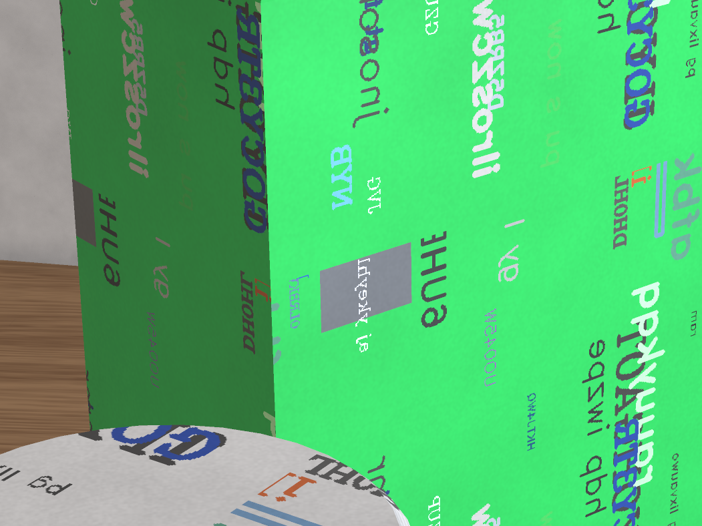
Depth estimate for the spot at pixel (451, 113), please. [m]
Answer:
0.38 metres from the camera.
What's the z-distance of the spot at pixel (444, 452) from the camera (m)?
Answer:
That's 0.404 metres.
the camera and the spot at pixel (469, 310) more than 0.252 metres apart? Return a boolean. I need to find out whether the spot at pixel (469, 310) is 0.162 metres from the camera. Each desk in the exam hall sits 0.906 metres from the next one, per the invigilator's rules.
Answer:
true
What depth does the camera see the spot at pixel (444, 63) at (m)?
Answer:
I'd say 0.376 metres.
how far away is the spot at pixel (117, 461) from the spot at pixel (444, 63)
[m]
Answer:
Just about 0.096 metres.
